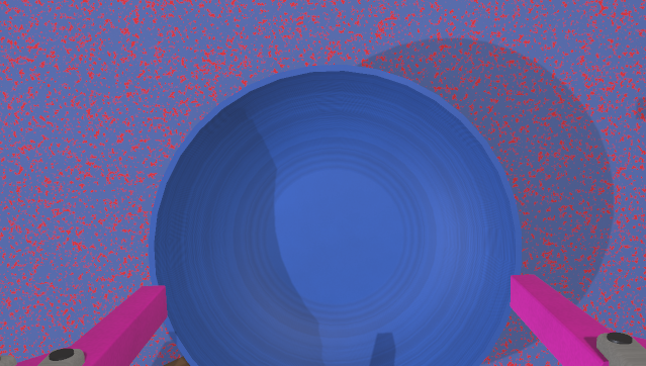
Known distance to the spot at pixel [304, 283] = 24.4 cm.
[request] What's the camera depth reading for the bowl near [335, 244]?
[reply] The camera is 24.2 cm from the bowl near [335, 244].
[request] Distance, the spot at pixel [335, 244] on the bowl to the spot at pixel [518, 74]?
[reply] I get 11.1 cm.
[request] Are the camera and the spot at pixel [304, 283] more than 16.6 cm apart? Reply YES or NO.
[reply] YES
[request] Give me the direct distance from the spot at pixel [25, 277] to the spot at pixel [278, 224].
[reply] I get 12 cm.
